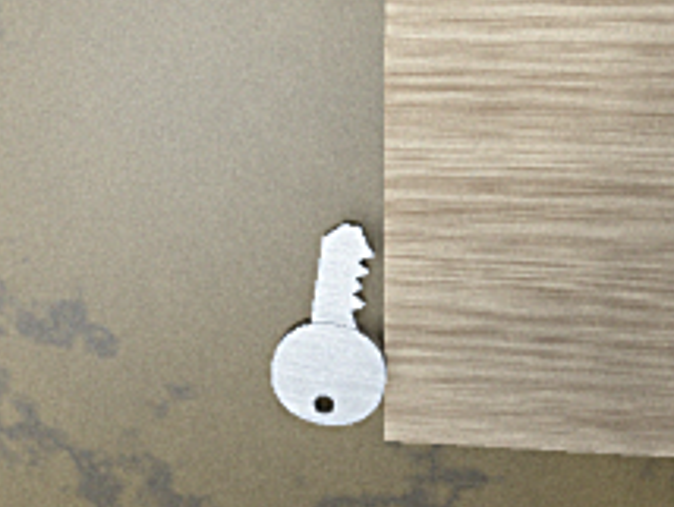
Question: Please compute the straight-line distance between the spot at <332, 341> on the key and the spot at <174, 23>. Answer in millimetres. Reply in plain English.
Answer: About 60 mm apart.

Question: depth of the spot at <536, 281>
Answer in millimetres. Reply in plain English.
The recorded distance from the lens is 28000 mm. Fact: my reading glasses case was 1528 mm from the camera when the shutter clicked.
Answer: It looks closer to 201 mm, so I'd double-check that 28000 mm.

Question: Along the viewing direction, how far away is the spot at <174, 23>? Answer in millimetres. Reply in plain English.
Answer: Depth: 192 mm.

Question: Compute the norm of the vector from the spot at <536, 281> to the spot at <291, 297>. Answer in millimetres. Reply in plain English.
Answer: 43 mm

